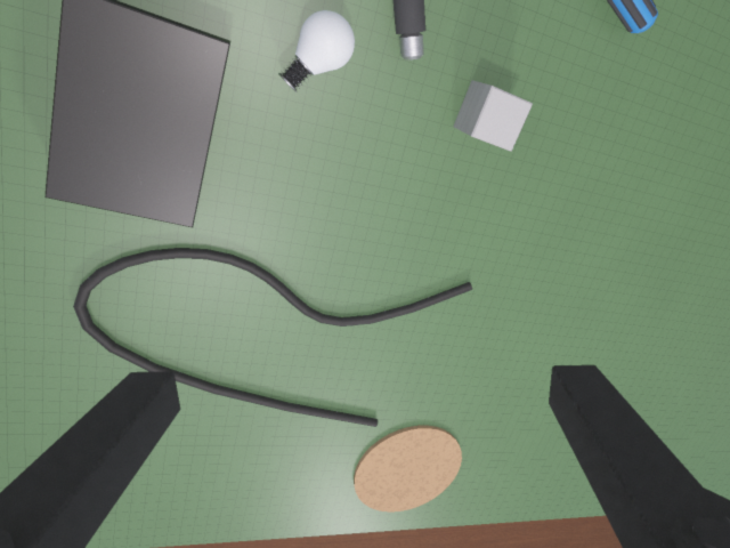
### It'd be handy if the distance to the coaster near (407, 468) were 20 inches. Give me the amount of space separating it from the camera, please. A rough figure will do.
18 inches

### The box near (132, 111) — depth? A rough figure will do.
10 inches

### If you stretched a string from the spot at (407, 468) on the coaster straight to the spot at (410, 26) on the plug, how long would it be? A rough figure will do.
14 inches

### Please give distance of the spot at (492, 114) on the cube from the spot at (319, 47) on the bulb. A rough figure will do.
4 inches

